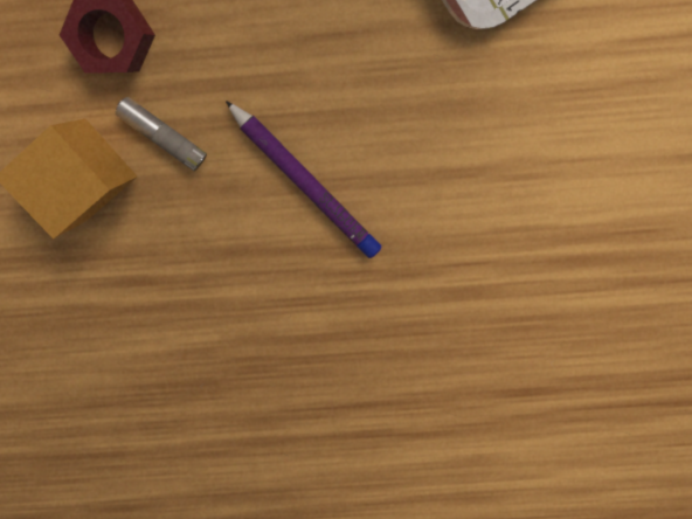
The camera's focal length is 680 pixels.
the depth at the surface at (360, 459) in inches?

14.7 inches

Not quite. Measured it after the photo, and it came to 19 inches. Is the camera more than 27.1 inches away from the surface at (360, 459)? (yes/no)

No

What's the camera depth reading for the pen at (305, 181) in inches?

16.4 inches

